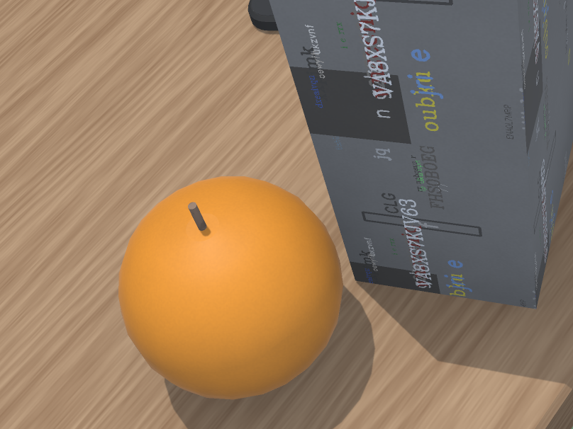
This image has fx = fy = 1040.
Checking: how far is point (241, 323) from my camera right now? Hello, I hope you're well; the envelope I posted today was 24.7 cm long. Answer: 28.7 cm
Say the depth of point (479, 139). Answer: 26.8 cm
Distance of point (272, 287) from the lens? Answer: 28.9 cm
